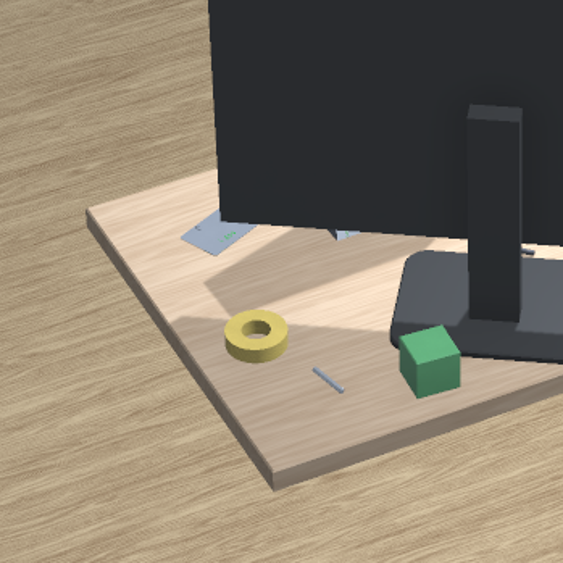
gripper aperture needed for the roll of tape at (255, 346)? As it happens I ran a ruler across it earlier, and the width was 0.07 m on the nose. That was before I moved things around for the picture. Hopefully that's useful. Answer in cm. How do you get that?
Actual span ≈ 7.0 cm (from the question)
There's nothing to calculate: the width is 7.0 cm.
